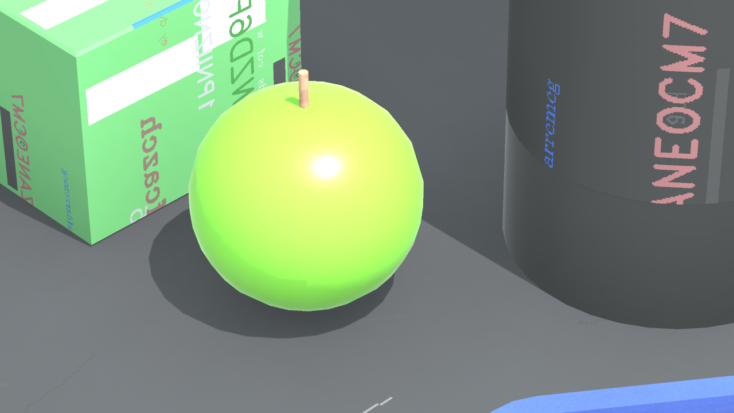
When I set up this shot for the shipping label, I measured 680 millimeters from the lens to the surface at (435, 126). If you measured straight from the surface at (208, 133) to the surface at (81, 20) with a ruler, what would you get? I get 42 millimeters.
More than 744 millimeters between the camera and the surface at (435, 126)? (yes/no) No
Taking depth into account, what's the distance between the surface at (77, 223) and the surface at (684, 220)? Straight line: 148 millimeters.
